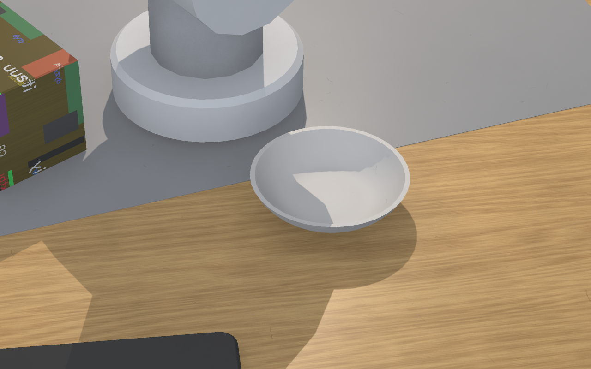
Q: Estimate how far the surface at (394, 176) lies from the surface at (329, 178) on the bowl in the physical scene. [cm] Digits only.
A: 4.2
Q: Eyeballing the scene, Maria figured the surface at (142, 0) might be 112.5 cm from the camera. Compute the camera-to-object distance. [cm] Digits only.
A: 108.3
